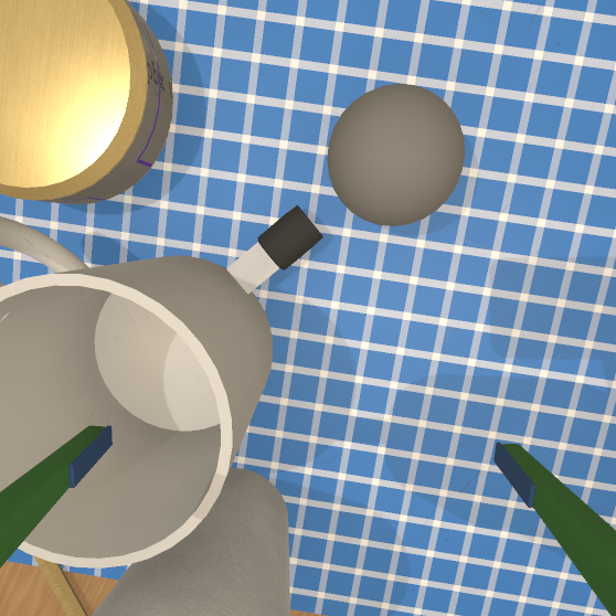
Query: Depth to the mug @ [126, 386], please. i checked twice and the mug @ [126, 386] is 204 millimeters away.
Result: 204 millimeters
